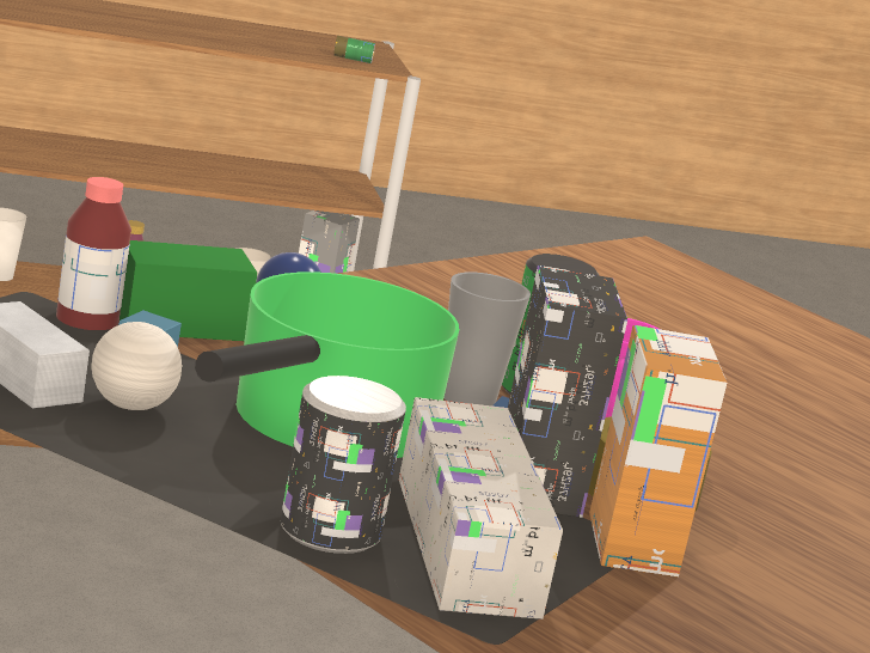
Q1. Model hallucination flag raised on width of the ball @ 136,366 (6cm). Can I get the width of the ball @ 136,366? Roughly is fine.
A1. It's about 7cm across.

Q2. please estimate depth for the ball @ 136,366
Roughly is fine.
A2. 164cm or so.

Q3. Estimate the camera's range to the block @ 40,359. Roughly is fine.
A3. Estimated at 163cm.

